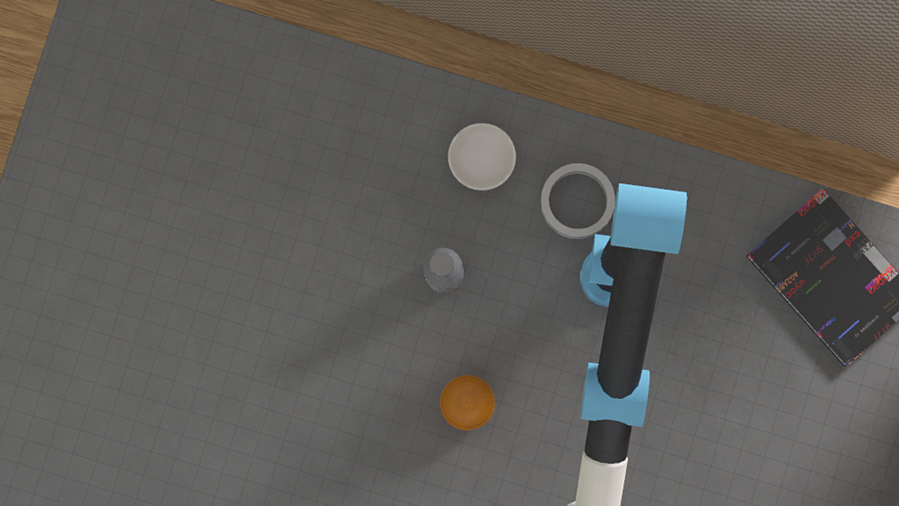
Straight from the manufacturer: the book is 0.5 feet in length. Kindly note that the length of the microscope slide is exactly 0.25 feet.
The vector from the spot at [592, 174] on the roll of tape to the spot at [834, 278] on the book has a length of 0.9 feet.
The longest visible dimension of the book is 0.5 feet.
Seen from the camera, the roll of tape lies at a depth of 6.4 feet.
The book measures 0.4 feet across.
